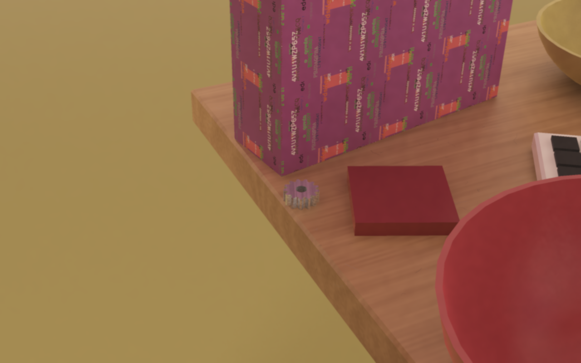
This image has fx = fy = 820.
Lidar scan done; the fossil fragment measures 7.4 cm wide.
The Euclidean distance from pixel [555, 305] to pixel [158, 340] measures 109.3 cm.
